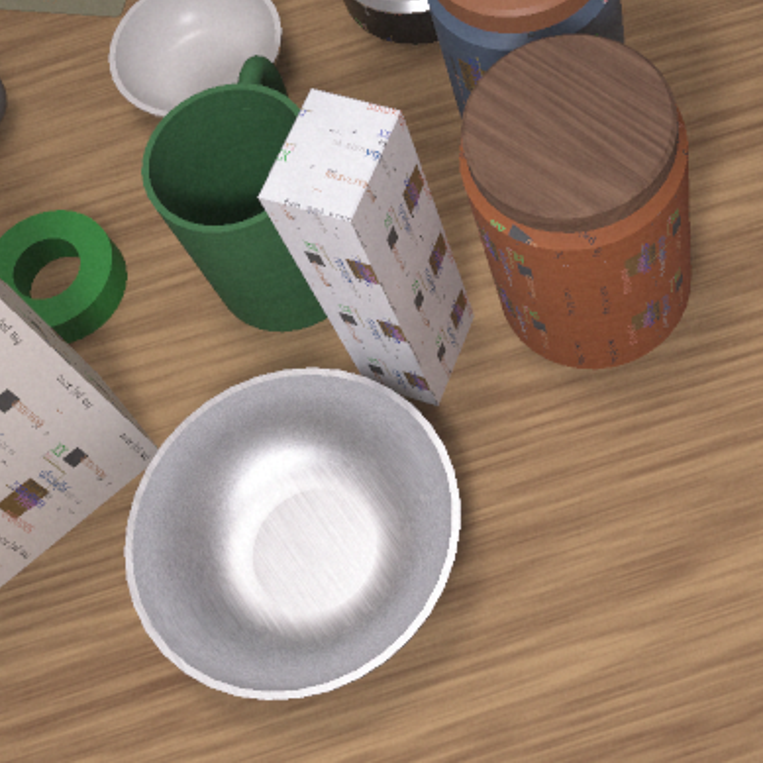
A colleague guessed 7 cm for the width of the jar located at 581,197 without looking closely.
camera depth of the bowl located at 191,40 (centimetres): 72
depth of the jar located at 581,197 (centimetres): 50
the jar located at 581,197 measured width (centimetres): 8
